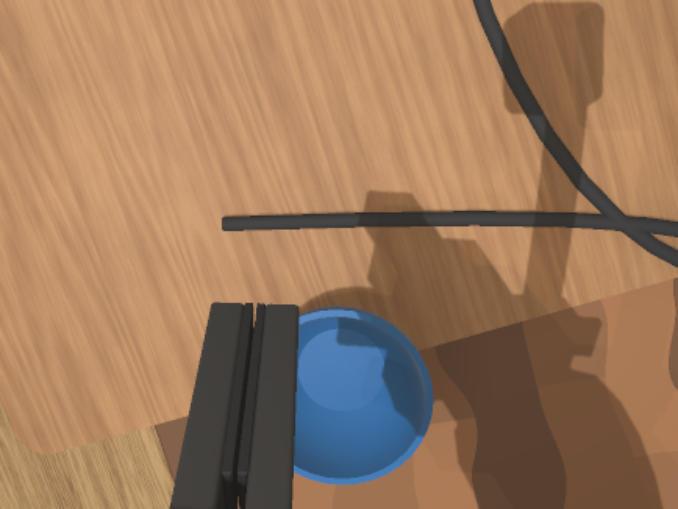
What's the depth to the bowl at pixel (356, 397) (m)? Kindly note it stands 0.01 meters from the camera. 0.01 meters can't be right. It looks like about 0.298 meters.
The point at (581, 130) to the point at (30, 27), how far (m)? Approx. 0.253 meters
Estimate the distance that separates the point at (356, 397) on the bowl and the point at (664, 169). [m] Approx. 0.174 meters
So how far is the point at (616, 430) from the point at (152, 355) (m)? Approx. 0.228 meters
